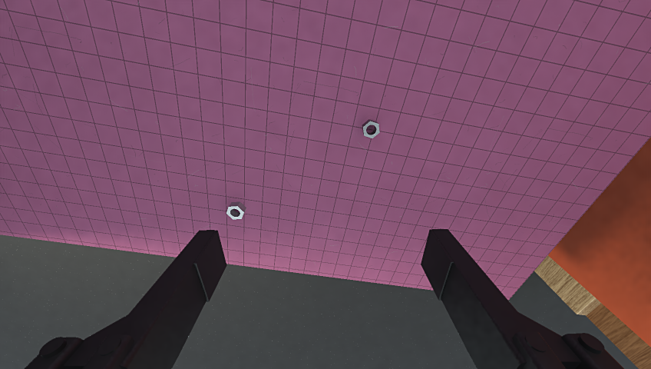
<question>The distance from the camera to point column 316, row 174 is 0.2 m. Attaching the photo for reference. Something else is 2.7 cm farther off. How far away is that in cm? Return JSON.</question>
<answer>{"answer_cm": 22.7}</answer>
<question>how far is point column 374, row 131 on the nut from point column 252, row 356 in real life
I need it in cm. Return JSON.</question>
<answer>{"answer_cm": 189.1}</answer>
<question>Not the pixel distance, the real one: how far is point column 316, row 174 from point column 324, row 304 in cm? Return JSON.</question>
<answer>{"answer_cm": 127}</answer>
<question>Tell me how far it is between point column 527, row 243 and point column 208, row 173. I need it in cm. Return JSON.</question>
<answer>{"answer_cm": 31.7}</answer>
